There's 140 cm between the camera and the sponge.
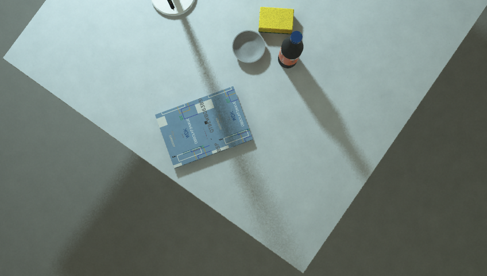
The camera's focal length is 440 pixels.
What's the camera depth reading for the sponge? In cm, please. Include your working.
Distance from the camera = 140.0 cm (your figure)
Answer: 140.0 cm
